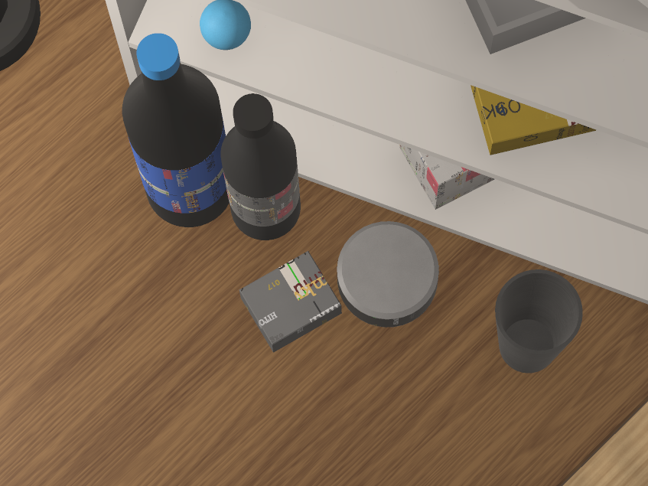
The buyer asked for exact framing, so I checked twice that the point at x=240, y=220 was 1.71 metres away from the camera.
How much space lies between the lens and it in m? 1.71 metres
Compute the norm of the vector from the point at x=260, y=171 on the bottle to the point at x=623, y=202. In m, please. 0.28 metres
